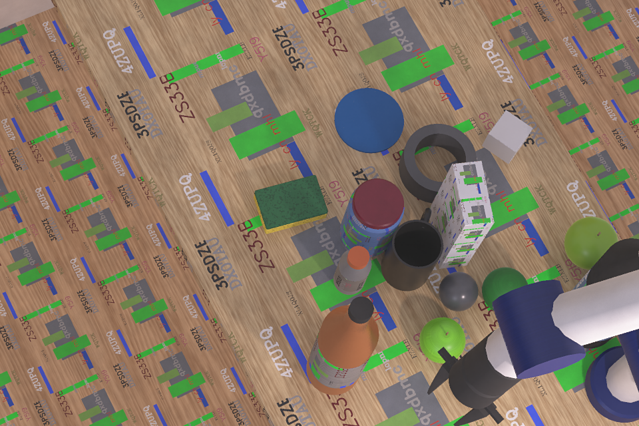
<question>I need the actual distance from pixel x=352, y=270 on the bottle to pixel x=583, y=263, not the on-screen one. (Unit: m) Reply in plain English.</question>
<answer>Around 0.35m.</answer>
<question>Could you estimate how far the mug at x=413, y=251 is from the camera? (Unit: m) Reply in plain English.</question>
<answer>I'd say 2.23m.</answer>
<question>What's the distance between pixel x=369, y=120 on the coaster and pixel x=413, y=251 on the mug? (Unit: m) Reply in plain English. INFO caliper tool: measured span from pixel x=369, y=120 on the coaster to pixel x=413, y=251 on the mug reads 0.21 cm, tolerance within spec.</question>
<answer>It looks closer to 0.21m, so I'd double-check that 0.21 cm.</answer>
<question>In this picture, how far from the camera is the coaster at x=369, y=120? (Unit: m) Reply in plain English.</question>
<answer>The camera is 2.29m from the coaster at x=369, y=120.</answer>
